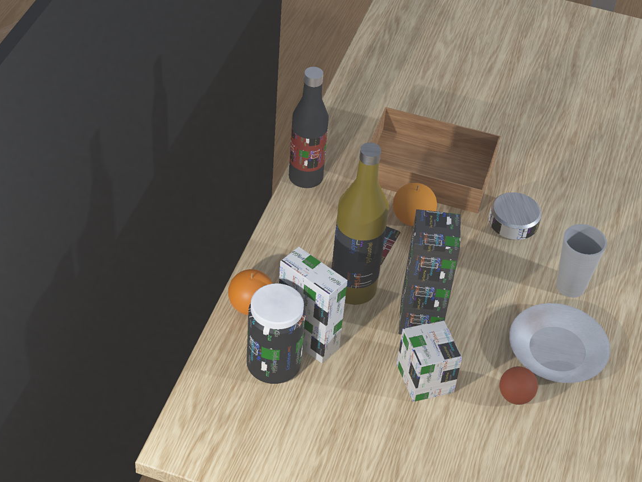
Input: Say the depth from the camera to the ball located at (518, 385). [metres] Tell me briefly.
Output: Depth: 1.9m.
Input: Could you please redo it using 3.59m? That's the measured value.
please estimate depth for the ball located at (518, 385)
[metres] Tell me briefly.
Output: The camera is 3.59m from the ball located at (518, 385).
